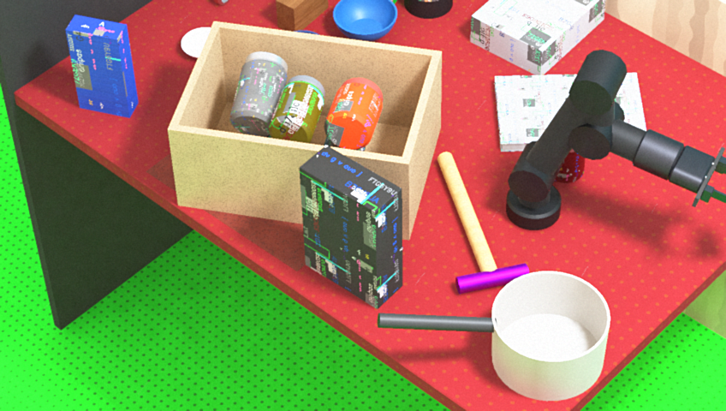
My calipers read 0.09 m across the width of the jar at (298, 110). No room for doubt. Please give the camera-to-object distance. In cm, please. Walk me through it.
Physical size ~ 9.0 cm (given)
Edges: (278, 102), (318, 117)
Size in the image = sqrt((318 - 278)**2 + (117 - 102)**2) = 43 px
Focal length ~ 1830 px
Depth = focal length * physical size / size in the image = 1830 * 9.0 / 43 = 383.0 cm
